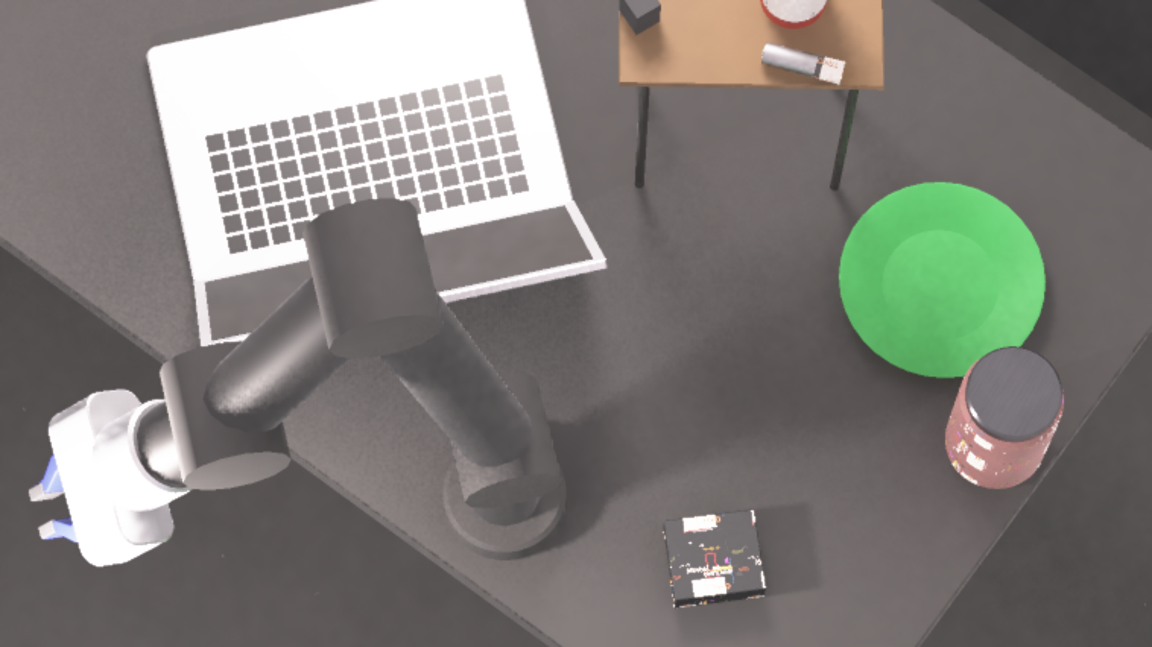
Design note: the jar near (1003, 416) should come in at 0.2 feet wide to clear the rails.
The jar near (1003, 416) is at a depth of 9.8 feet.
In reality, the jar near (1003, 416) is 0.3 feet wide.
